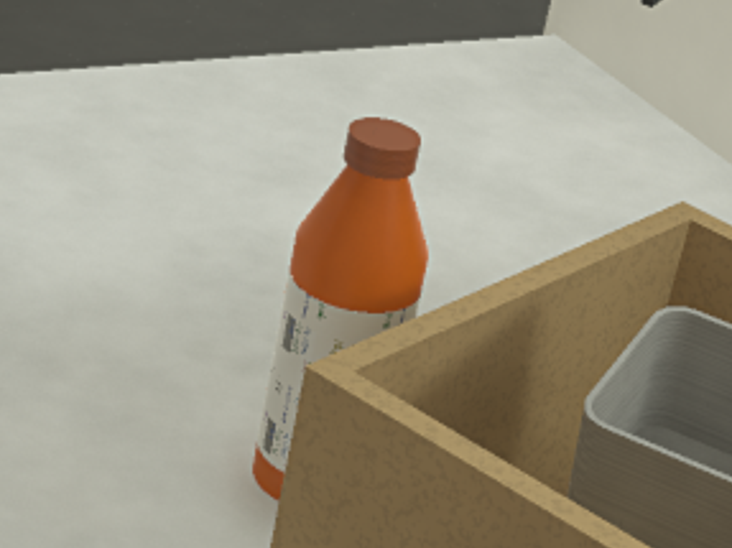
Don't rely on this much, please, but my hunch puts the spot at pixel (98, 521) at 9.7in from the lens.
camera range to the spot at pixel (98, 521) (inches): 39.5
